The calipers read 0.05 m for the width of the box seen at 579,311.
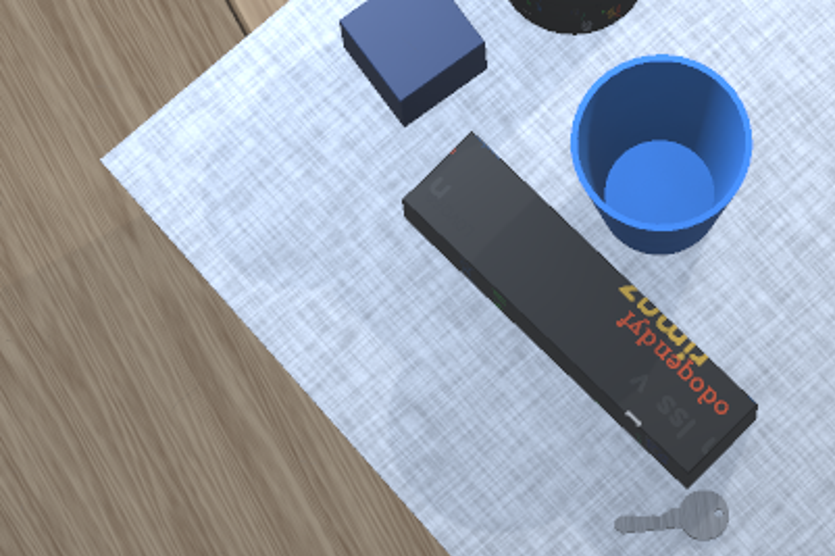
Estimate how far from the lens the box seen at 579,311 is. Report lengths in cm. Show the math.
Physical span ≈ 5.0 cm (your figure)
Endpoints: (540, 349), (615, 271)
Span in pixels = sqrt((615 - 540)^2 + (349 - 271)^2) = 108 px
Focal length ≈ 5310 px
Distance from the camera = focal length * physical span / span in pixels = 5310 * 5.0 / 108 = 245.8 cm
